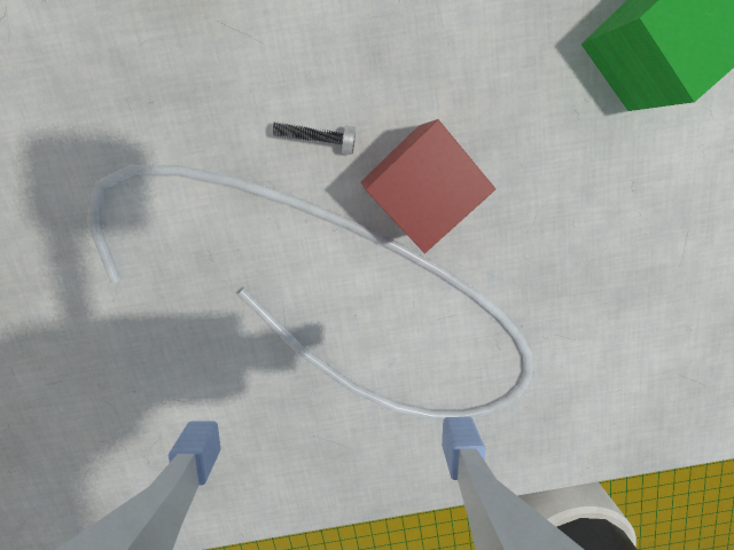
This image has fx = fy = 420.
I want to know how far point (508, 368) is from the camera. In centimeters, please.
Roughly 28.9 cm
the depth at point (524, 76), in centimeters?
Roughly 23.6 cm
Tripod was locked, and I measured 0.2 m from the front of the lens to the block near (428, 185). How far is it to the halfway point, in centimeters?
10 cm
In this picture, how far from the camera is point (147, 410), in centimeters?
Roughly 28.4 cm
